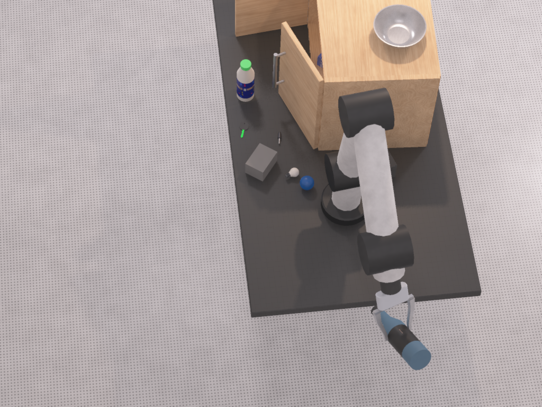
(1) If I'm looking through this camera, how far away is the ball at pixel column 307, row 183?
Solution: about 413 centimetres
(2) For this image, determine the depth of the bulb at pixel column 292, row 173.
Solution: about 416 centimetres
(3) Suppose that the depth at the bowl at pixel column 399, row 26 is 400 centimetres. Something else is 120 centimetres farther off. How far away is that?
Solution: 520 centimetres
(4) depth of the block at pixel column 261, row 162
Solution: about 411 centimetres
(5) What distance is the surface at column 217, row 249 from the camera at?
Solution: about 479 centimetres
